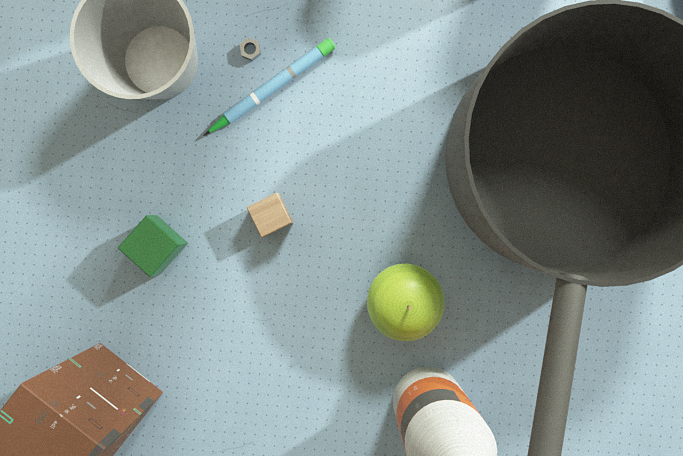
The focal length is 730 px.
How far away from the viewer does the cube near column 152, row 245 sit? 58.6 centimeters.
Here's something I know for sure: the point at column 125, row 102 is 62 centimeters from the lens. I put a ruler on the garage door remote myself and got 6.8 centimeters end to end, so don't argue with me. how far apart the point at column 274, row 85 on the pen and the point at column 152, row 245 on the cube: It comes to 16.6 centimeters.
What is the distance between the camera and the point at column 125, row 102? I'll go with the given 62 centimeters.
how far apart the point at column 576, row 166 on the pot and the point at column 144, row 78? 37.4 centimeters
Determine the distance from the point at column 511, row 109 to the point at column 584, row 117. I get 6.2 centimeters.
